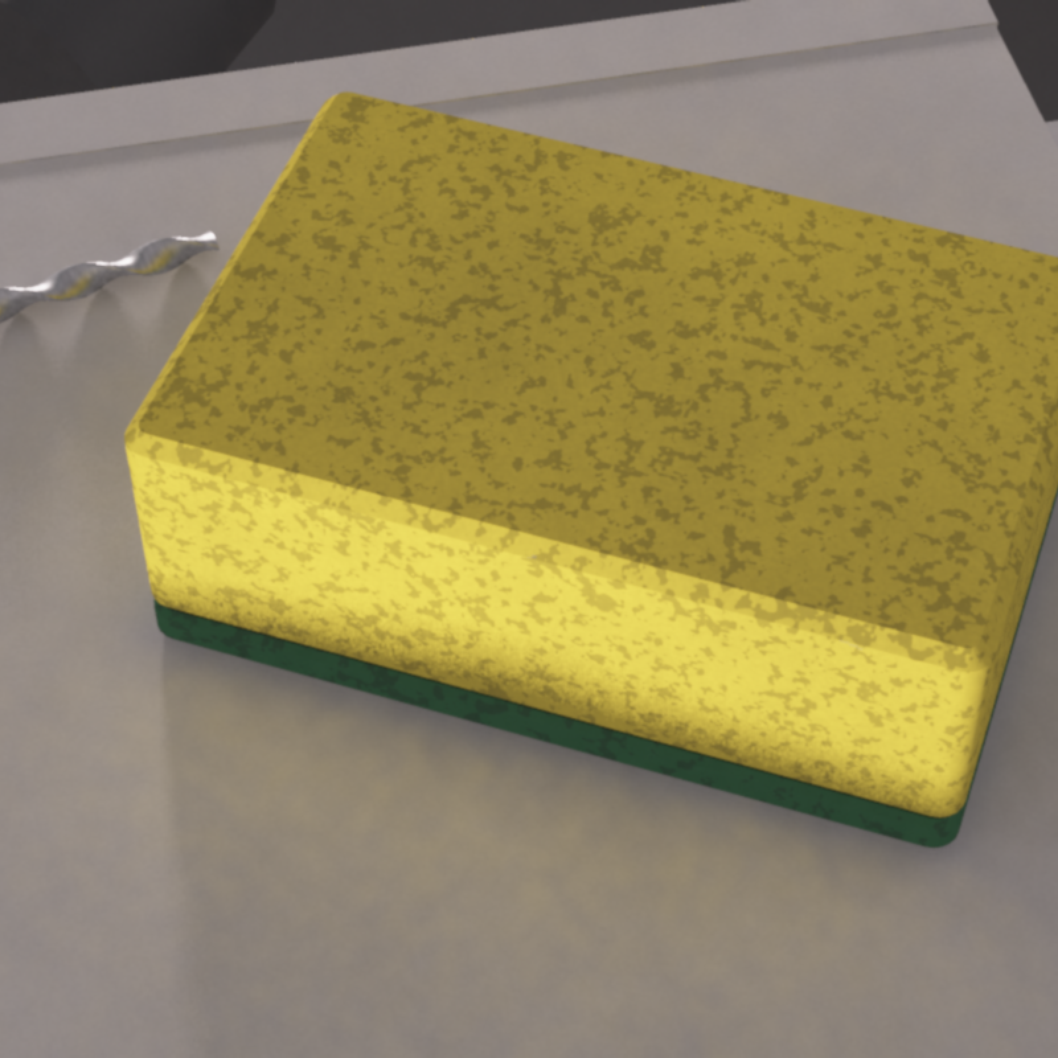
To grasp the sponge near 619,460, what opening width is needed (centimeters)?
11.2 centimeters.
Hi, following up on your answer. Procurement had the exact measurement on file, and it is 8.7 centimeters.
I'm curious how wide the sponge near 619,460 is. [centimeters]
8.7 centimeters.
